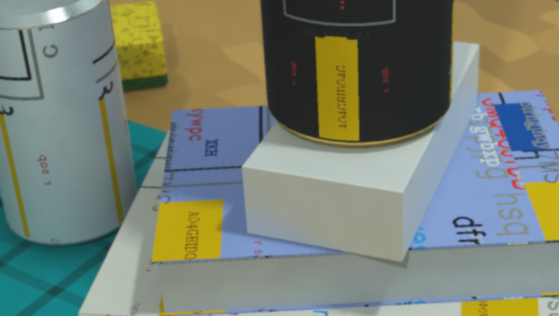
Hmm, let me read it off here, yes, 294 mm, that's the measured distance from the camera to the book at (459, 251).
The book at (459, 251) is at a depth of 294 mm.
